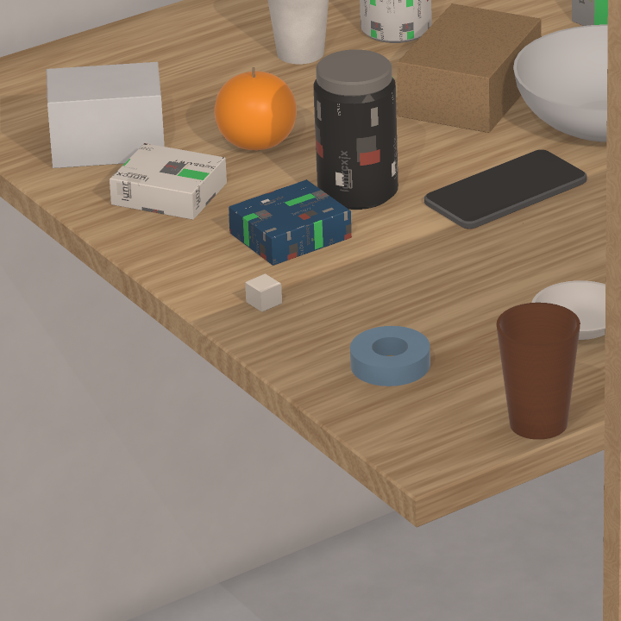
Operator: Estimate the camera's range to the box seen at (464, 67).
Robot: around 11.3 feet
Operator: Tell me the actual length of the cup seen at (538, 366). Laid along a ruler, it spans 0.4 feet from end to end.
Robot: 0.4 feet
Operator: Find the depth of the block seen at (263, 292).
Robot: around 11 feet
